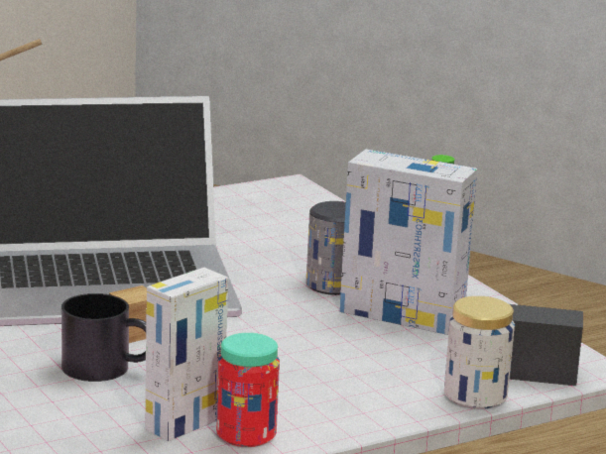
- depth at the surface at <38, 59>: 5.18 meters
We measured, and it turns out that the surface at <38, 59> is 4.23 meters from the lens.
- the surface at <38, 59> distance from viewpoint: 4.23 meters
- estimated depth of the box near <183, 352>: 1.59 meters
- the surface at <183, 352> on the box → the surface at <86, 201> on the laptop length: 0.47 meters
